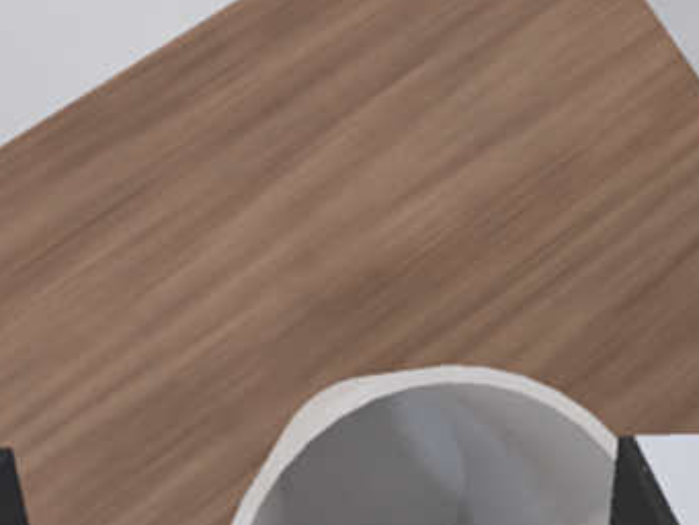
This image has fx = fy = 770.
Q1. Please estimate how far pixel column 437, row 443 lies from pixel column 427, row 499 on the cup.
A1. That's roughly 1.7 centimetres.

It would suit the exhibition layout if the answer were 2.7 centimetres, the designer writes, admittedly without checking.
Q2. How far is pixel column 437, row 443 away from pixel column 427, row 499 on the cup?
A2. The distance is about 1.7 centimetres.

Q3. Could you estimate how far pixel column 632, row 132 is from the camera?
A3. Estimated at 25.8 centimetres.

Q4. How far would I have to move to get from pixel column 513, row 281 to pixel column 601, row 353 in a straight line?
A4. That's roughly 3.8 centimetres.

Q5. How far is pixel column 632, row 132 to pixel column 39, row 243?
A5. My estimate is 19.3 centimetres.

